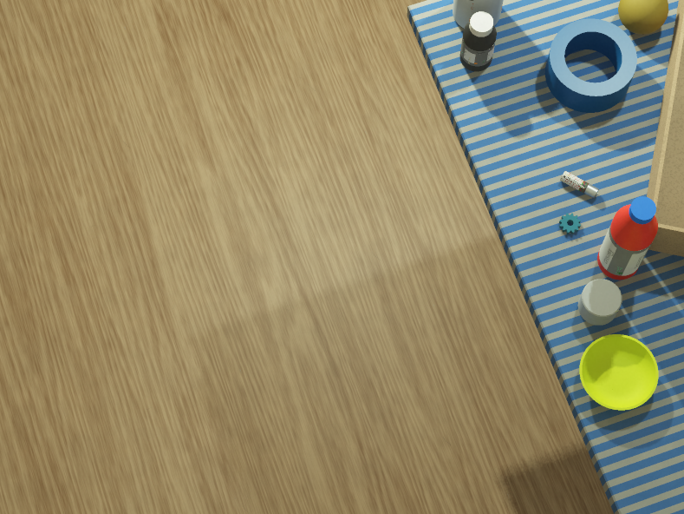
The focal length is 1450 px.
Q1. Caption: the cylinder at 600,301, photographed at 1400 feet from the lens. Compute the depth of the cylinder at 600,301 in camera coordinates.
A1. It looks closer to 5.9 feet, so I'd double-check that 1400 feet.

